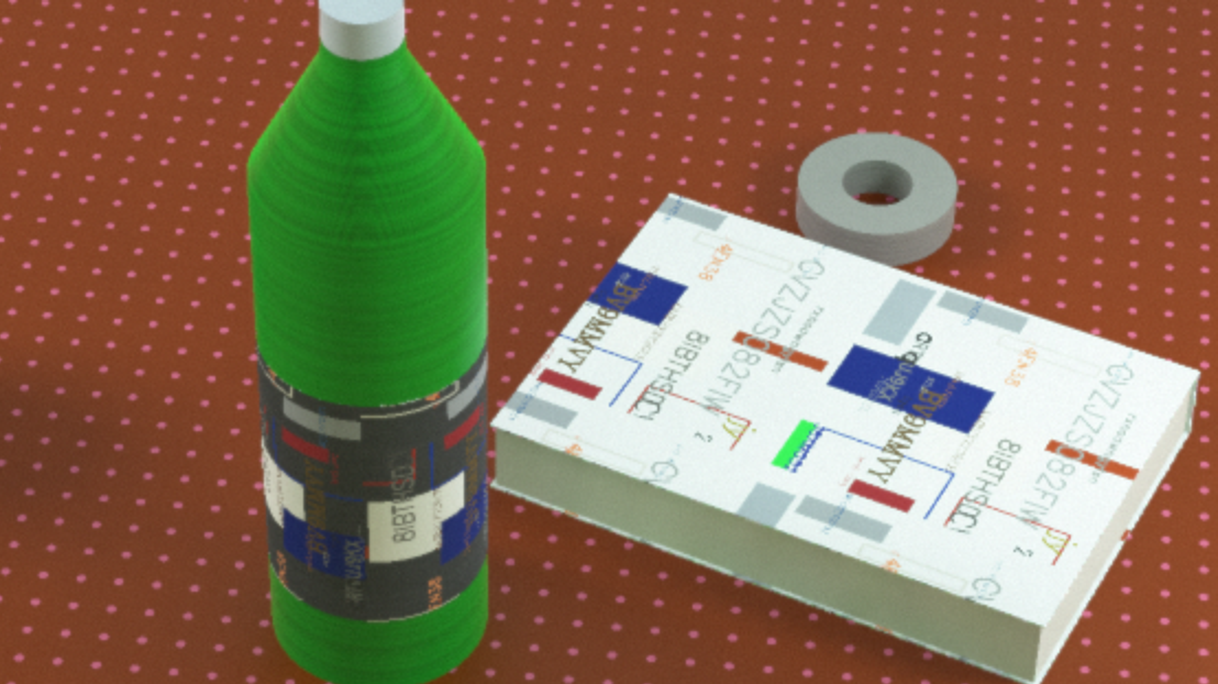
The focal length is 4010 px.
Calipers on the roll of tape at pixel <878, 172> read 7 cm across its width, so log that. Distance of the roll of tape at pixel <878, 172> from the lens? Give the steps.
True size = 7.0 cm (from the question)
Endpoints: (800, 169), (953, 220)
Size in pixels = sqrt((953 - 800)**2 + (220 - 169)**2) = 161 px
Depth = focal length * true size / size in pixels = 4010 * 7.0 / 161 = 174.3 cm
